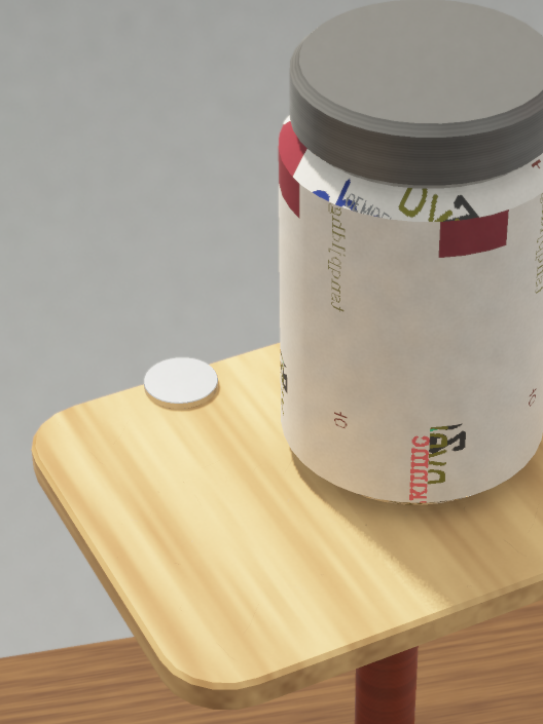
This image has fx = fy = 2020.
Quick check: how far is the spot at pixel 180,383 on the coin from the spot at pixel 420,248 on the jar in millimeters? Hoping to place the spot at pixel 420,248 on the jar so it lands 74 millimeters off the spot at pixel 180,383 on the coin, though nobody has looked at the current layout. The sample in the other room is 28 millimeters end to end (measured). approx. 102 millimeters
